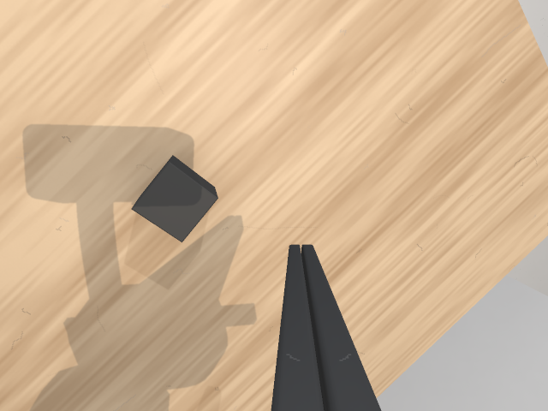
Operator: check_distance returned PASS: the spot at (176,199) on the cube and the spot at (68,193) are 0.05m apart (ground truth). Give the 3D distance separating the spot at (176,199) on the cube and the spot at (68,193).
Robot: 0.05m
